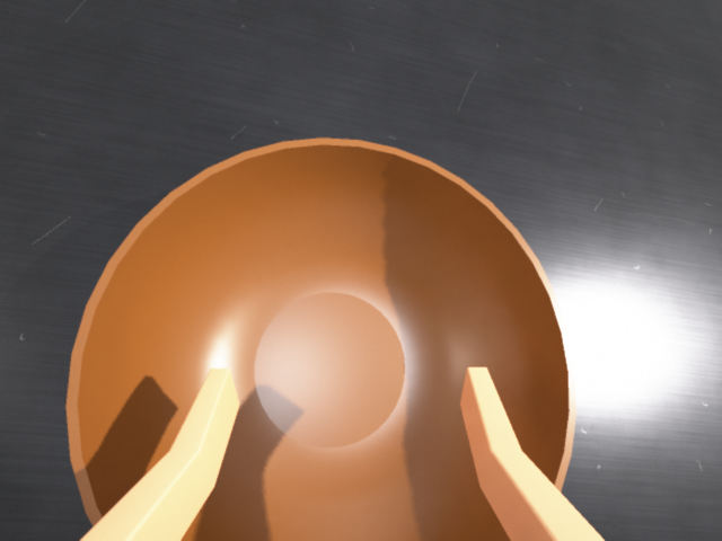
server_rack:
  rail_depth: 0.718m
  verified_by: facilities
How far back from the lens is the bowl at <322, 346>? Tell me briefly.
0.193m.
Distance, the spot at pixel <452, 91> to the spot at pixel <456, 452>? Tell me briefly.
Estimated: 0.203m.
